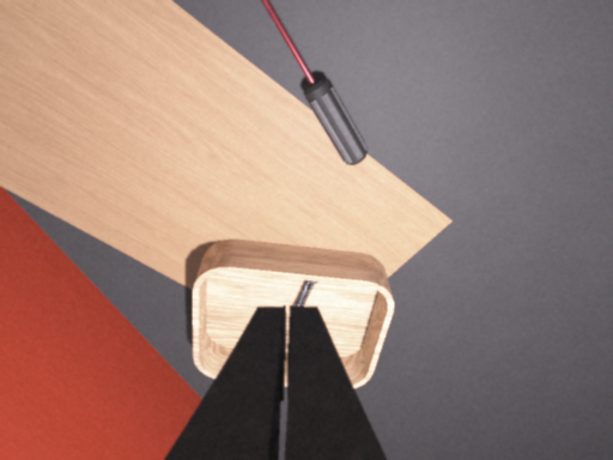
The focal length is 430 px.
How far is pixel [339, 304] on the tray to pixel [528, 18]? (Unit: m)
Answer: That's roughly 0.327 m.
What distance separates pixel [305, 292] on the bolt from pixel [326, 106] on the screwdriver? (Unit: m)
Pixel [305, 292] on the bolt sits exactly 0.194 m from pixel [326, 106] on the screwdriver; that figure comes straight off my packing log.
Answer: I get 0.194 m.
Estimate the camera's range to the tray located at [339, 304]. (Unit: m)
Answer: It's 0.465 m away.
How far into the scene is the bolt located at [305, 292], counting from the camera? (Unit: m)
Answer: It's 0.442 m away.
